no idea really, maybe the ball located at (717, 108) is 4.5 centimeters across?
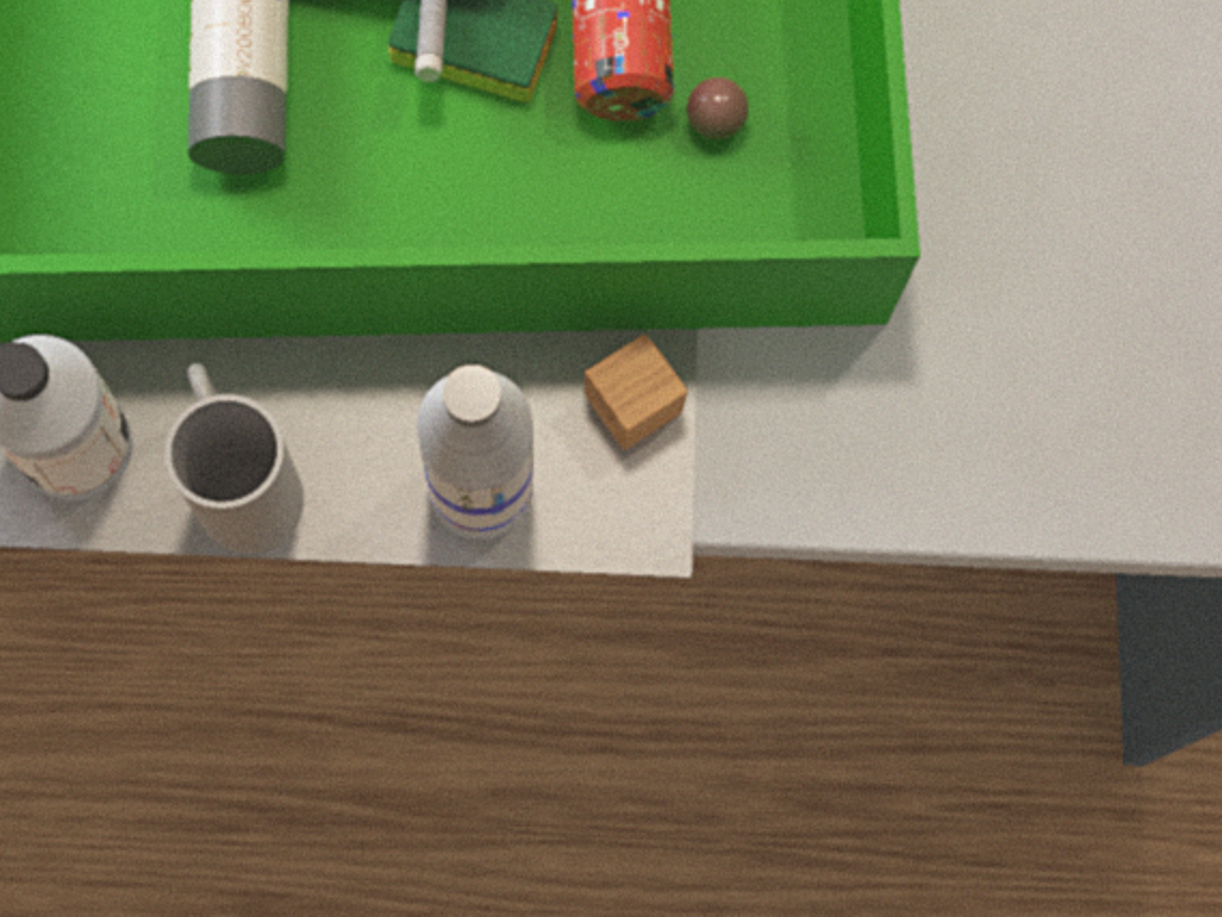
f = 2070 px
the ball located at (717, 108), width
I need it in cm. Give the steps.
Distance from the camera ≈ 130.4 cm
Endpoints: (687, 108), (747, 108)
Size in the image = 747 − 687 = 60 px
True size = distance from the camera × size in the image / focal length = 130.4 × 60 / 2070 = 3.8 cm
